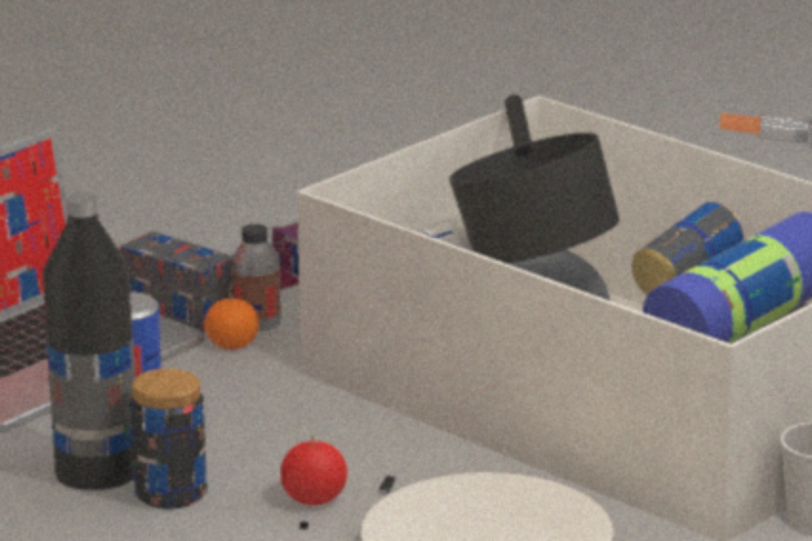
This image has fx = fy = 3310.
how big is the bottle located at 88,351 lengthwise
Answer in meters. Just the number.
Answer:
0.32
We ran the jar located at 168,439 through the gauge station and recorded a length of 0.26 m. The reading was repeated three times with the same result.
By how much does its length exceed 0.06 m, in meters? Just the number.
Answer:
0.2
